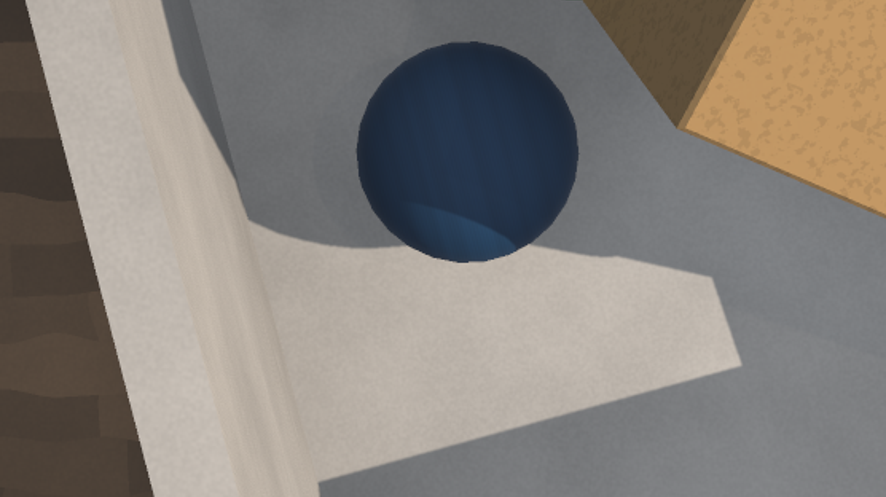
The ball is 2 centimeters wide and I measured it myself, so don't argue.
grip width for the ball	2 centimeters.
